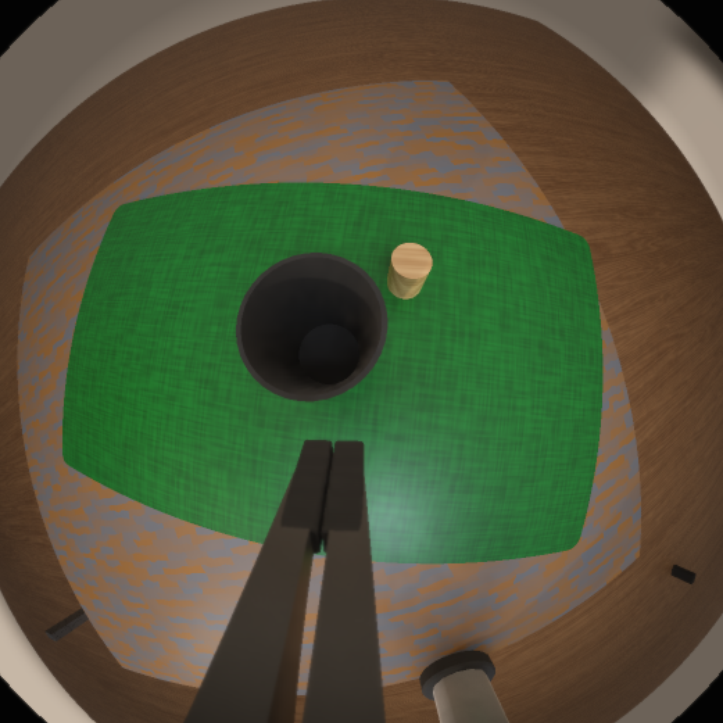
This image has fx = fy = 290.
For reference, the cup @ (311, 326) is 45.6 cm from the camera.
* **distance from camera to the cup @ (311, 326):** 45.6 cm.
